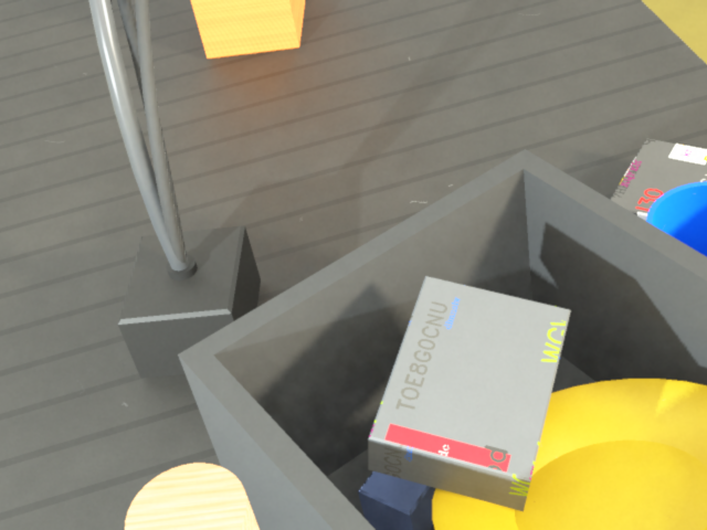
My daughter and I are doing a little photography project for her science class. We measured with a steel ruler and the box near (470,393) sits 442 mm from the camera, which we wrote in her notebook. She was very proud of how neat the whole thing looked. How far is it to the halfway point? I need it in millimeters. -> 221 mm
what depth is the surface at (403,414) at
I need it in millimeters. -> About 436 mm
